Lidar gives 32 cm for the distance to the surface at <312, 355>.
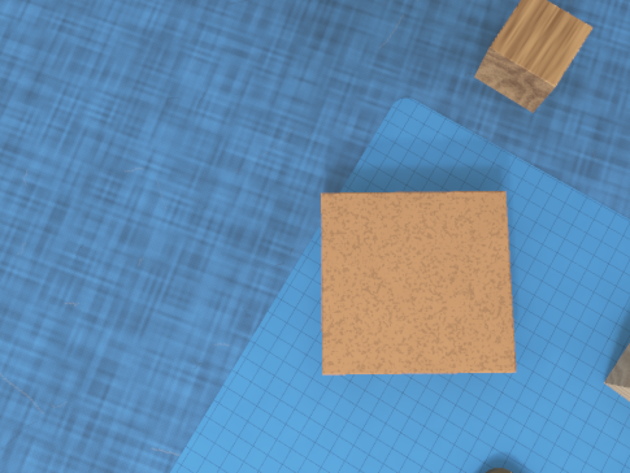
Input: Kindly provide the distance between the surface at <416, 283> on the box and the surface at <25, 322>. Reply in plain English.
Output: Straight line: 20 cm.
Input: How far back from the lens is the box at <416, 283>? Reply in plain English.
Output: The camera is 29.9 cm from the box at <416, 283>.
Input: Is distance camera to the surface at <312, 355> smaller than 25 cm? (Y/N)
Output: N
